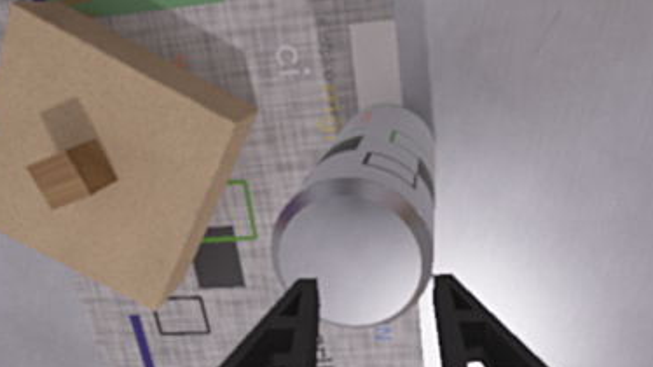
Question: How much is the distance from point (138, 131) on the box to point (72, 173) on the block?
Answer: Approx. 3.6 cm.

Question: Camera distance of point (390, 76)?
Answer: Approx. 27.4 cm.

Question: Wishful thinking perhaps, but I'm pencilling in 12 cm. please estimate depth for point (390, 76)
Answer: Approx. 27.4 cm.

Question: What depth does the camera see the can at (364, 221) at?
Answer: Approx. 15.8 cm.

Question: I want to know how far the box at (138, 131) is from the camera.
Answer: Approx. 27.3 cm.

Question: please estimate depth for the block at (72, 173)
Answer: Approx. 26 cm.

